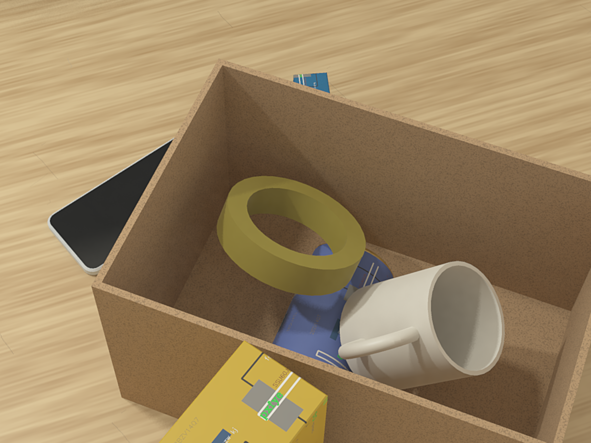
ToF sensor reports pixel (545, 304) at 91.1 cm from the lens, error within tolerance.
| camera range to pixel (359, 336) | 80.2 cm. |
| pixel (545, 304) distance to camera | 91.1 cm. |
